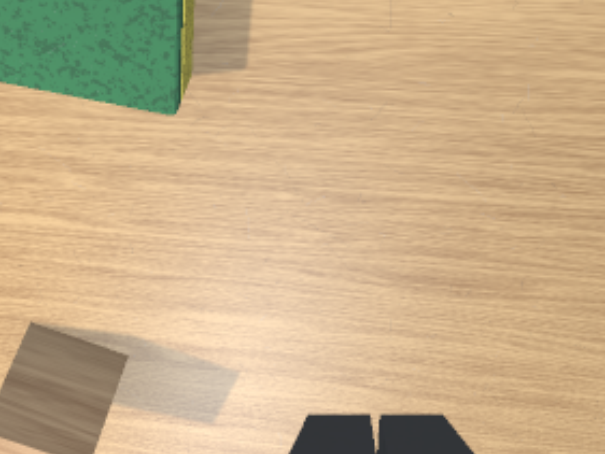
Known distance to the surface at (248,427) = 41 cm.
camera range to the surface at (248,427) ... 41 cm
